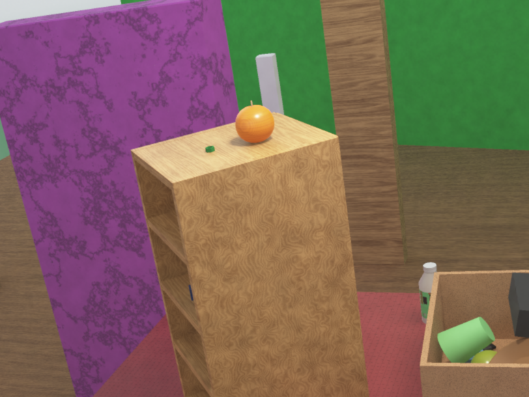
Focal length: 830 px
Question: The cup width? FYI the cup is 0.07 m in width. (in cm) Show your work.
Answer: Physical size ≈ 7.0 cm (as stated)
Answer: 7.0 cm
